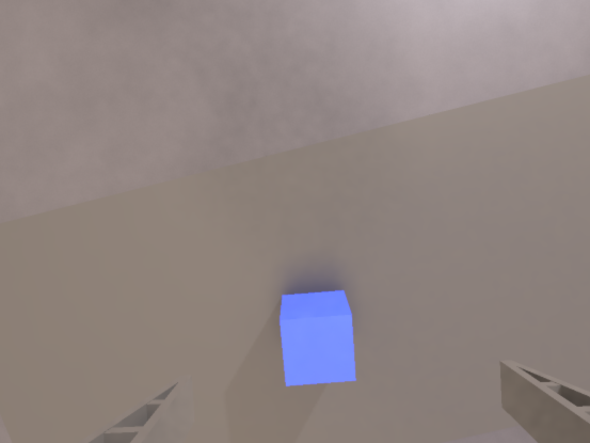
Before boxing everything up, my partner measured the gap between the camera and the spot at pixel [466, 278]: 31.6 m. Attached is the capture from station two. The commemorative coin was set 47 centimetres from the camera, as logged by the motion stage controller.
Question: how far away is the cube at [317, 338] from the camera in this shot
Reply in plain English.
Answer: 27.5 centimetres, roughly.

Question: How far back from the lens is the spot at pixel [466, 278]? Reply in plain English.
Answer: About 31.6 centimetres, going by the photo. Is 31.6 m a typo?

